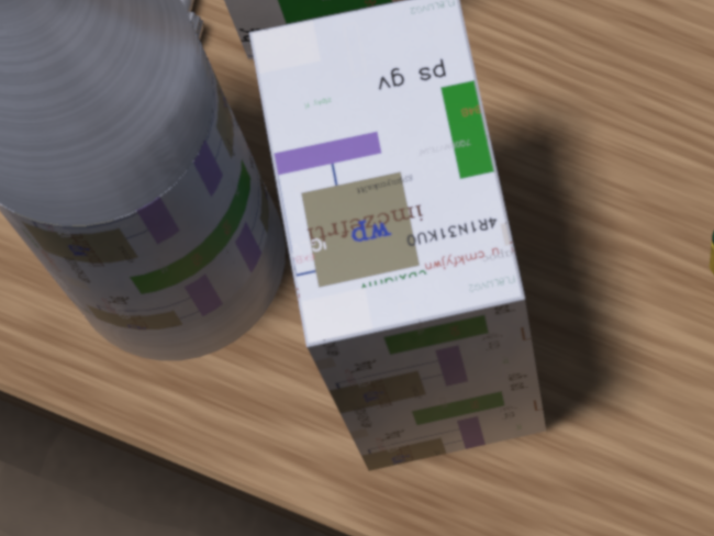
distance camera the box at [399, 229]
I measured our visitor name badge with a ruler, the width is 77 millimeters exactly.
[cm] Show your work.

Real size ~ 6.1 cm
Edges: (290, 255), (504, 211)
Apparent size = sqrt((504 - 290)**2 + (255 - 211)**2) = 218 px
Focal length ~ 2340 px
Depth = focal length * real size / apparent size = 2340 * 6.1 / 218 = 65.5 cm
